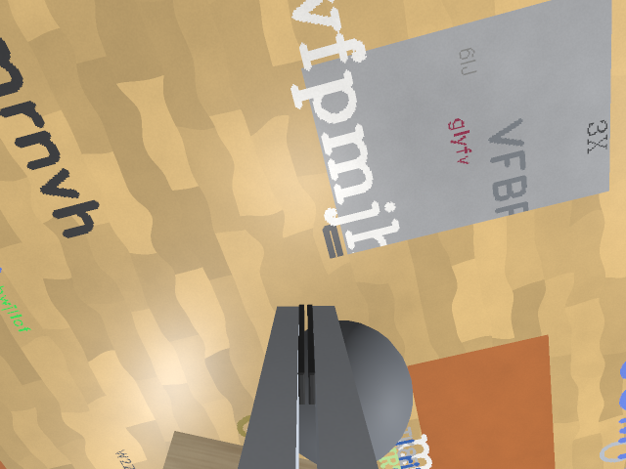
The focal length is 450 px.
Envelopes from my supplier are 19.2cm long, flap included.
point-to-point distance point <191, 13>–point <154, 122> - 4.7cm
